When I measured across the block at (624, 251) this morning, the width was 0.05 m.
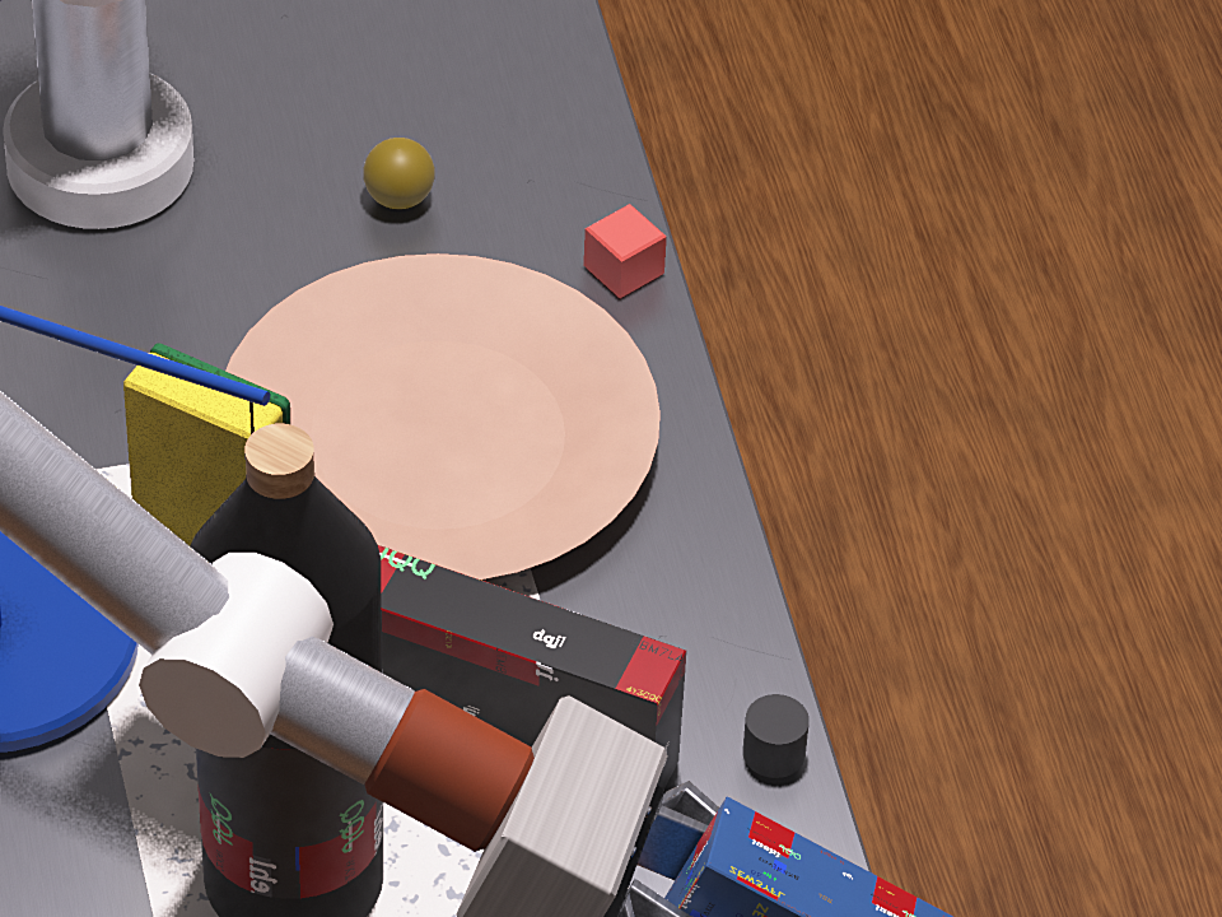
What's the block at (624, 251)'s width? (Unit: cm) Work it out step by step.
Real size: about 5.0 cm (from the question)
There's nothing to calculate: the width is 5.0 cm.
